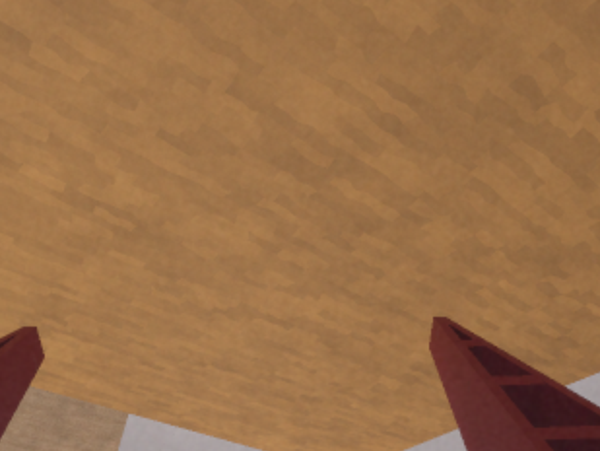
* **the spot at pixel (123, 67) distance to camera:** 29.3 cm
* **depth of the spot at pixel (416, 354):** 54.9 cm
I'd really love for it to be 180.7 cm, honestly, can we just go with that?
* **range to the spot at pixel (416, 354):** 54.9 cm
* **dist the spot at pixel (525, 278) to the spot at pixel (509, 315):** 6.5 cm
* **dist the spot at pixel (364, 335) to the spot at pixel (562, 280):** 21.8 cm
